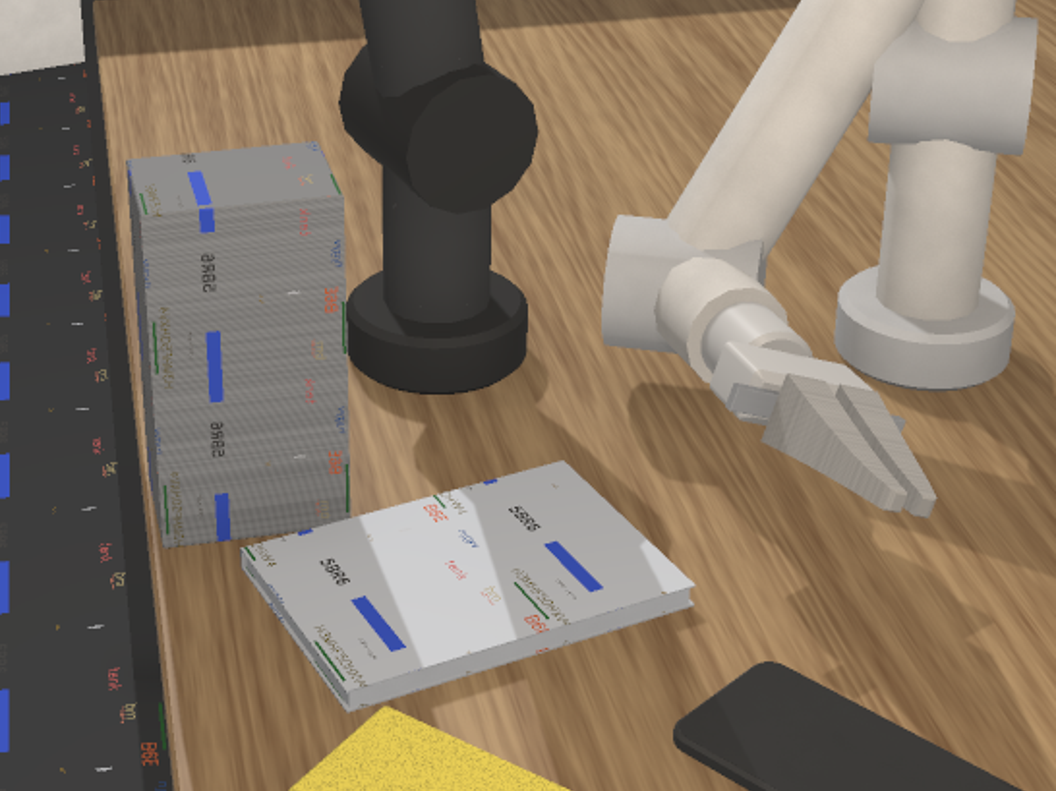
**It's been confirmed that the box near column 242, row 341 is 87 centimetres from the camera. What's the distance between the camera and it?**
It's 87 centimetres away.

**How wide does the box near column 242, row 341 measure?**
8.7 centimetres wide.

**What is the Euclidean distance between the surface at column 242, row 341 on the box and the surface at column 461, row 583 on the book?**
13.4 centimetres

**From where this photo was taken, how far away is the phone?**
It's 74.8 centimetres away.

